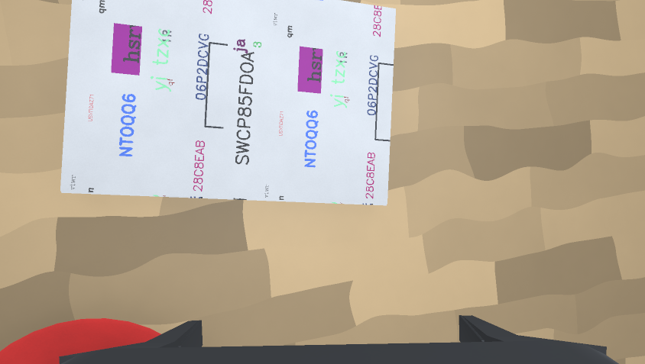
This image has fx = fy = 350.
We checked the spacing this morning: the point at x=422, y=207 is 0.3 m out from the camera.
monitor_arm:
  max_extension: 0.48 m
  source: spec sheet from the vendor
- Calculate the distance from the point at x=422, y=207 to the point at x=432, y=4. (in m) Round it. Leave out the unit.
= 0.18
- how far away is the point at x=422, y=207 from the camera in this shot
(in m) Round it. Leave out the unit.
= 0.3
